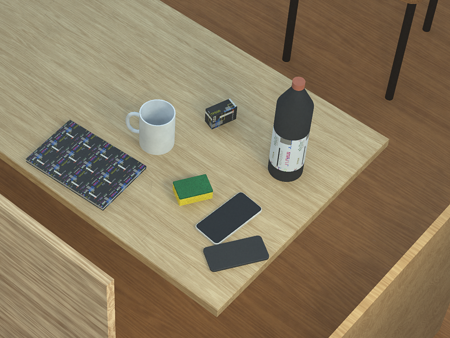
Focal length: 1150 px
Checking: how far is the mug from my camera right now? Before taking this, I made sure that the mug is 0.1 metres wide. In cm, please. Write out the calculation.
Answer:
Physical size = 10.0 cm (your figure)
Opposite edges: (139, 138), (175, 115)
Apparent size = √((175 - 139)² + (138 - 115)²) = 43 px
Depth = focal length × physical size / apparent size = 1150 × 10.0 / 43 = 267.4 cm
